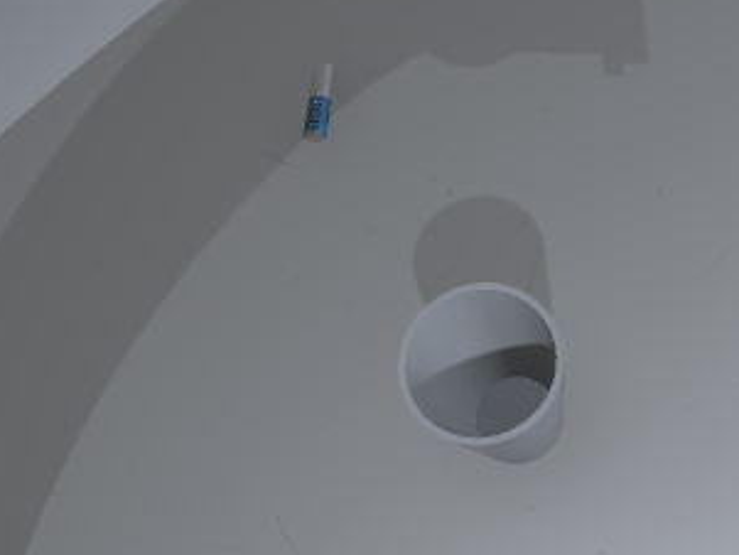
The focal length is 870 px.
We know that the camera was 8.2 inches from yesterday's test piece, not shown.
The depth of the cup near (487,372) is 16.7 inches.
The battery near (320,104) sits 20.8 inches from the camera.
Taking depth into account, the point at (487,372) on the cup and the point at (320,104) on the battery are 8 inches apart.
